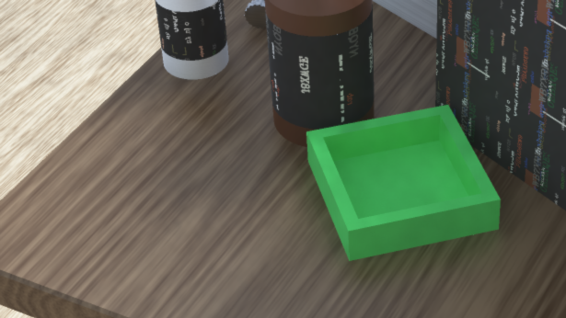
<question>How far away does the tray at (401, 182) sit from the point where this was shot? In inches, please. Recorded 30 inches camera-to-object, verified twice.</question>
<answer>30 inches</answer>
